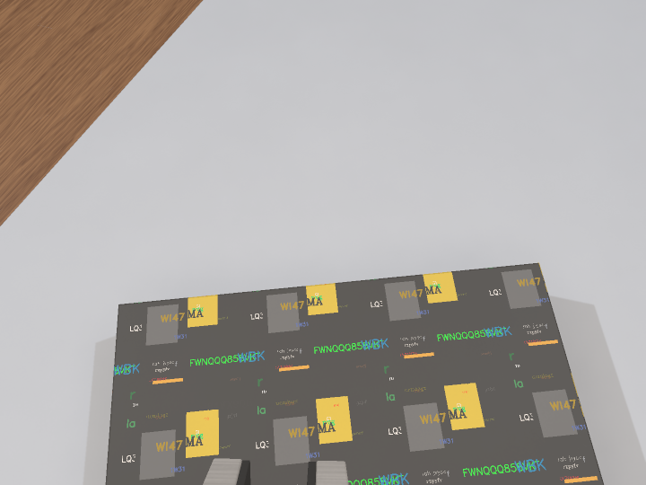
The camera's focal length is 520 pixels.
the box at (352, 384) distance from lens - 0.211 meters
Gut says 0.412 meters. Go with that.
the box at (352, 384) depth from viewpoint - 0.211 meters
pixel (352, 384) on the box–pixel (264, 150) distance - 0.15 meters
